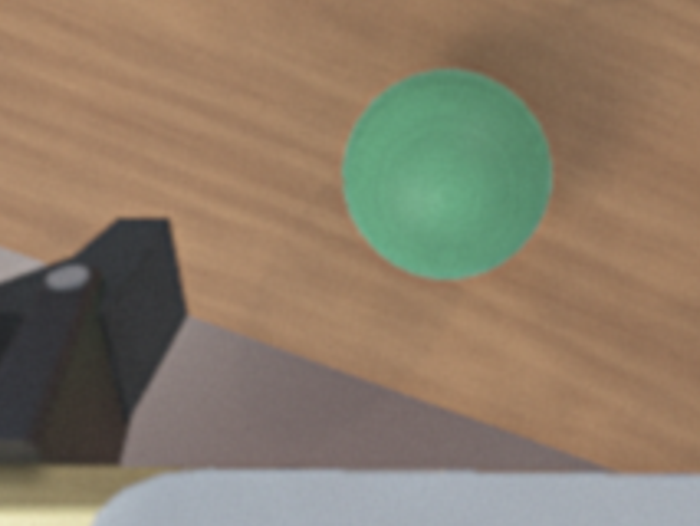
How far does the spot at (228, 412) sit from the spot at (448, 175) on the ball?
Close to 12.7cm.
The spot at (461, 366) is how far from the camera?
Estimated at 28.1cm.
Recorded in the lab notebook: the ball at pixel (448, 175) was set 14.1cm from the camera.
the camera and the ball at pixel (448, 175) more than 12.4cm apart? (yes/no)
Yes.
